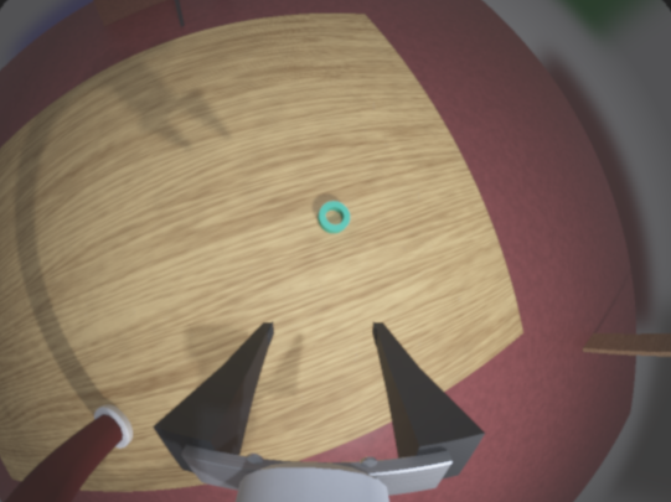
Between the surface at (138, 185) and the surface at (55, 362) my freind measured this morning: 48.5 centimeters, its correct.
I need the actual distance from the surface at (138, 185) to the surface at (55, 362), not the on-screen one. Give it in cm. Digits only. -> 48.5
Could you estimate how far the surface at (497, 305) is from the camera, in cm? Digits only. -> 57.3
